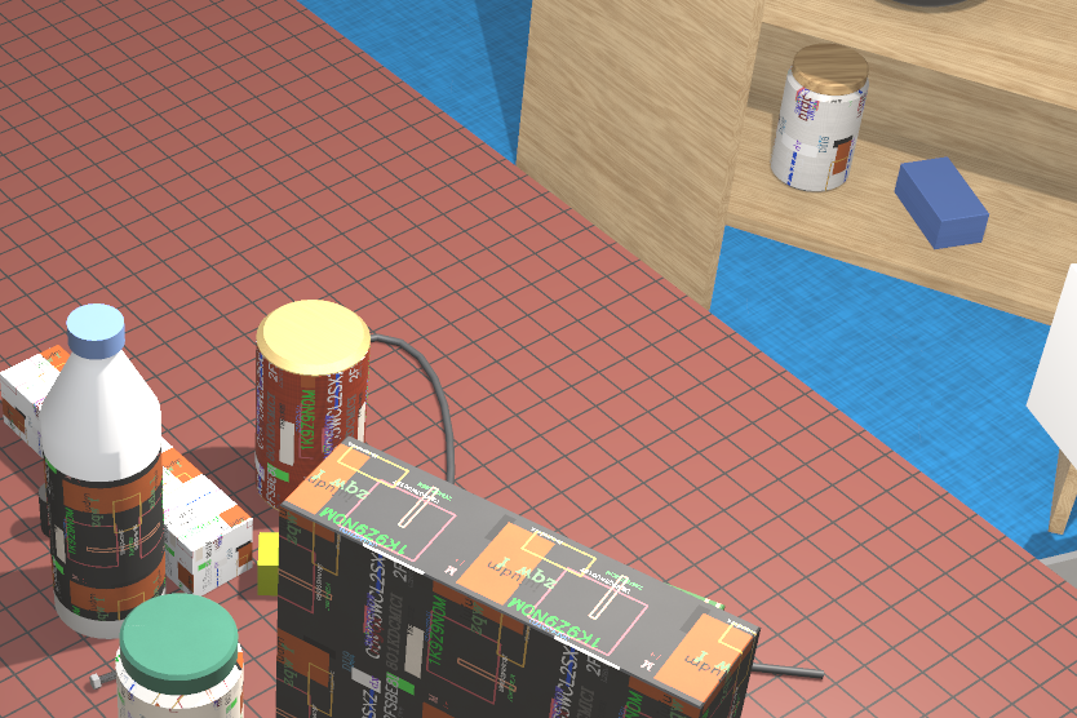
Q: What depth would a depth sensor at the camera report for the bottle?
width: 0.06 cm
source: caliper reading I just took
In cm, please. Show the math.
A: 0.06 cm can't be right, so I'll go by the picture.
True size ≈ 6.4 cm
Endpoints: (45, 473), (162, 469)
Size in pixels = √((162 − 45)² + (473 − 469)²) = 117 px
Focal length ≈ 2440 px
Distance from the camera = focal length × true size ÷ size in pixels = 2440 × 6.4 ÷ 117 = 133.5 cm
